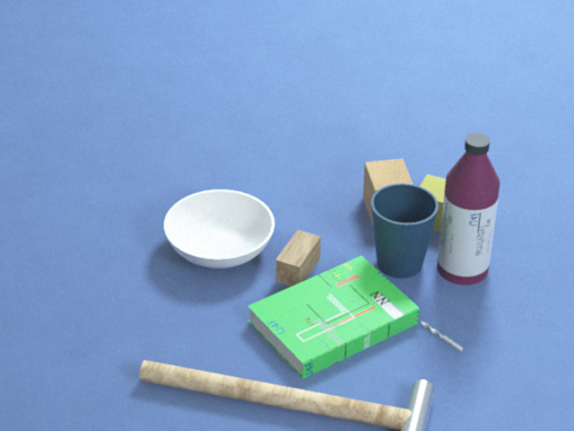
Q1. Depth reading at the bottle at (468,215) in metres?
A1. Roughly 1.73 metres.

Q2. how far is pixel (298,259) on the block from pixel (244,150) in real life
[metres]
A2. 0.3 metres or so.

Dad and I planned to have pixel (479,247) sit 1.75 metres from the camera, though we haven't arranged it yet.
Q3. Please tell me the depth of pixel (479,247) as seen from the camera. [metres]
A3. About 1.76 metres from the camera.

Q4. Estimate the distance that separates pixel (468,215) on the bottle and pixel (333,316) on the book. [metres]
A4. approx 0.21 metres

